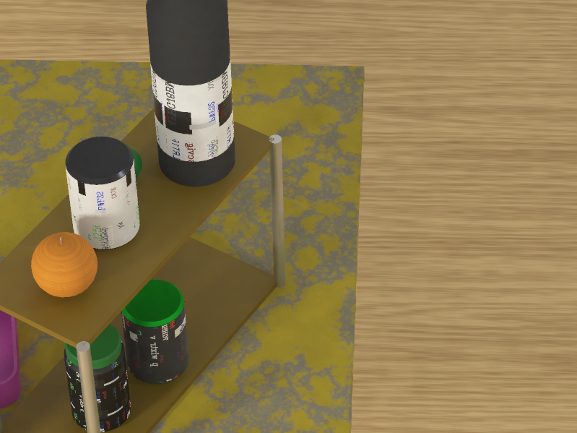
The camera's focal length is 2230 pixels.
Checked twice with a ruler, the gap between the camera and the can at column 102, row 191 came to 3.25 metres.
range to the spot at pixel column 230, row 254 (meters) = 3.79
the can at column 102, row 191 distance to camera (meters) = 3.25
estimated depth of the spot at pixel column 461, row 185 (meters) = 5.14
